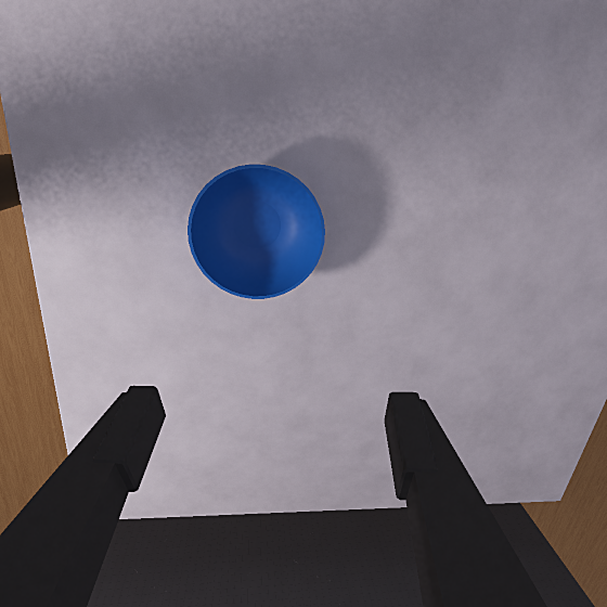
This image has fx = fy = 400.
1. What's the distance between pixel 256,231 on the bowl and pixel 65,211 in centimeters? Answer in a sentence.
From pixel 256,231 on the bowl to pixel 65,211 it is 18.3 centimetres.
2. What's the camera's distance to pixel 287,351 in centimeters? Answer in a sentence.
The z-distance from the camera to pixel 287,351 is 47.2 centimetres.
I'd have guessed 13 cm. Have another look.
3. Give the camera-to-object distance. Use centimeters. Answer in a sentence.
The camera sees pixel 287,351 at a depth of 47.2 centimetres.
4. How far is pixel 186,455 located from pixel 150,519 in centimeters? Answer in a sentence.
A straight line from pixel 186,455 to pixel 150,519 would be 23.1 centimetres long.
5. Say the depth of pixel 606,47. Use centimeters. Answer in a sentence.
The range from the camera to pixel 606,47 is 38.1 centimetres.
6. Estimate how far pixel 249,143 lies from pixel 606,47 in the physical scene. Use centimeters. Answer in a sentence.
A string stretched from pixel 606,47 to pixel 249,143 would measure 35.3 centimetres.
